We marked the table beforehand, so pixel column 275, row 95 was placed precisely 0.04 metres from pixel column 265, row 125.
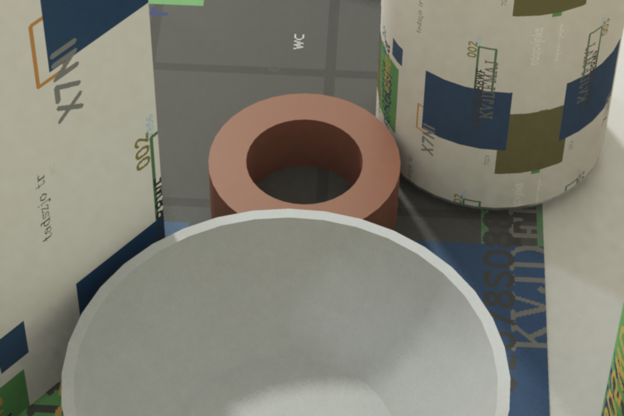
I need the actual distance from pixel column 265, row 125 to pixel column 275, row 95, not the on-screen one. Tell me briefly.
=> A string stretched from pixel column 265, row 125 to pixel column 275, row 95 would measure 0.04 metres.
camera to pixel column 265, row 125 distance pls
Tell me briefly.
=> Along the camera's viewing axis, pixel column 265, row 125 is 0.6 metres out.
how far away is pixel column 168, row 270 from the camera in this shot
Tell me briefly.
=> Seen from the camera, pixel column 168, row 270 lies at a depth of 0.55 metres.
